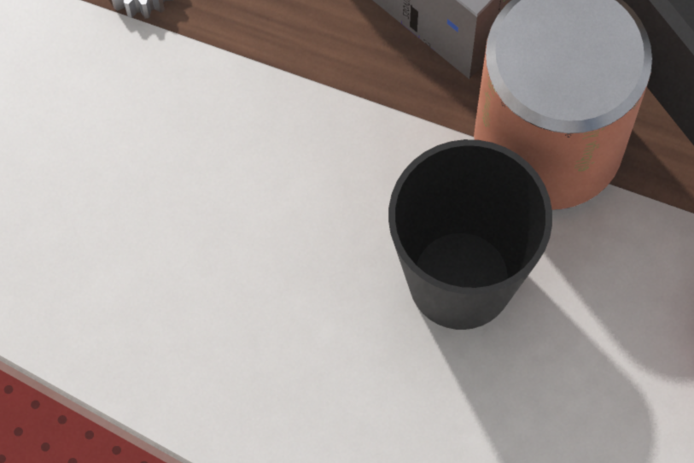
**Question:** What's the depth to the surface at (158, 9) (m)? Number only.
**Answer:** 1.024

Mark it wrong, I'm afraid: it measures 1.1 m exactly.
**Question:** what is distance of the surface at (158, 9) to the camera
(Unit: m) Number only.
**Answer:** 1.1

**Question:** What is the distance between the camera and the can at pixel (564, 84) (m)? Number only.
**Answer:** 0.958

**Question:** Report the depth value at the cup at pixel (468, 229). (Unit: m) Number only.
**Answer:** 1.05

